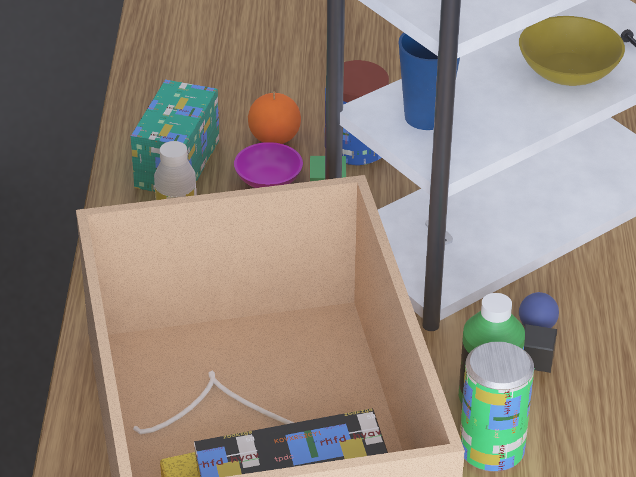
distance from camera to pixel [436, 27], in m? Roughly 1.8 meters.
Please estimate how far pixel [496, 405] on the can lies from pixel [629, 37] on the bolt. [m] Roughly 0.52 meters.
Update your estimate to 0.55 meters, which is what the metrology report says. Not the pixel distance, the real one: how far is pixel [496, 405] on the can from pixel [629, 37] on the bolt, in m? 0.55 meters.
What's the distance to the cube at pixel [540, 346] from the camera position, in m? Roughly 2.03 meters.
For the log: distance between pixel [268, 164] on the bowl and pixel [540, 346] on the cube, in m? Roughly 0.48 meters.
